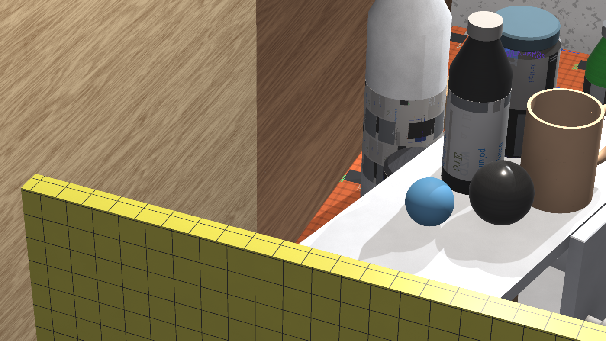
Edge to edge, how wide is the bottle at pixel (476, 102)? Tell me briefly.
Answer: 0.05 m wide.
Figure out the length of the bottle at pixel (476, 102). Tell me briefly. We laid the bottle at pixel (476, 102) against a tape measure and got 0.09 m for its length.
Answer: 0.09 m end to end.
